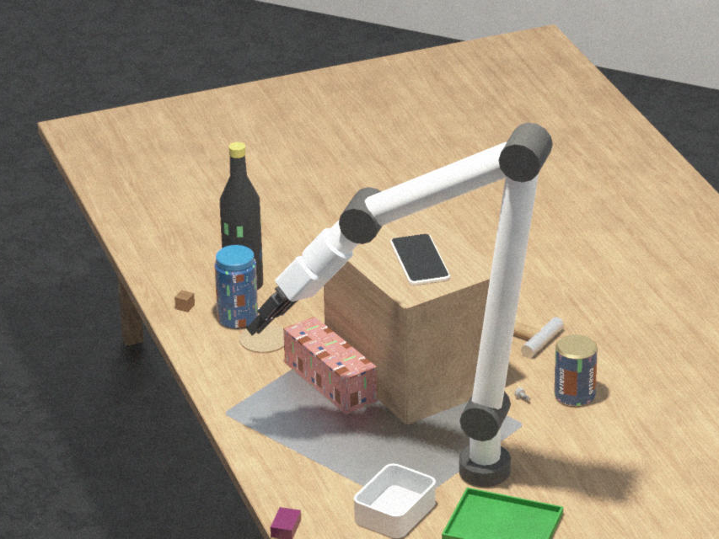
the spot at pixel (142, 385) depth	20 ft
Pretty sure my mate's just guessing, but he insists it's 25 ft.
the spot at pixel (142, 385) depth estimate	20 ft
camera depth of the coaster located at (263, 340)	16 ft
